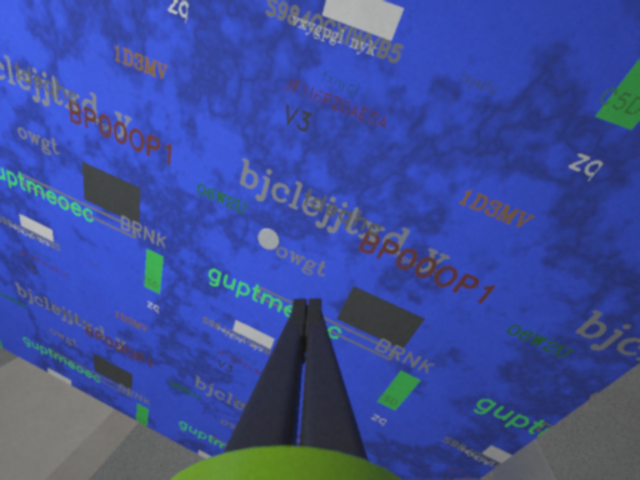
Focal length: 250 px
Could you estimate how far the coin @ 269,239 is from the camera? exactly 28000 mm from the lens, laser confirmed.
28000 mm can't be right. It looks like about 242 mm.

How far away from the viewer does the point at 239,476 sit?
The camera is 50 mm from the point at 239,476.

